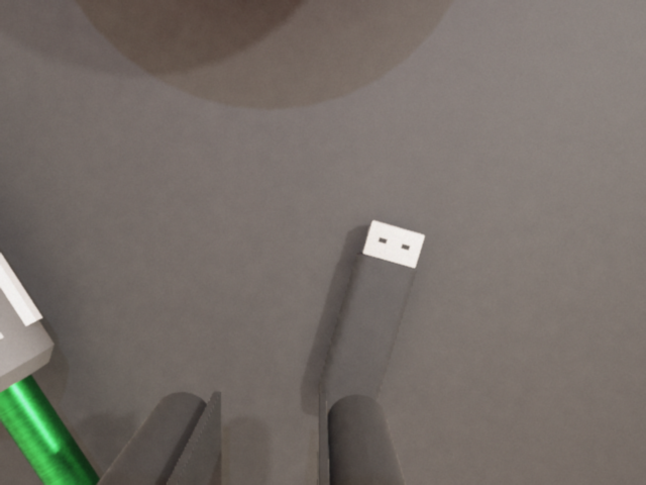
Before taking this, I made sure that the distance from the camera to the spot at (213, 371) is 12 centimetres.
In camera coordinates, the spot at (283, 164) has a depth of 12 centimetres.
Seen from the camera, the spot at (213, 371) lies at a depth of 12 centimetres.
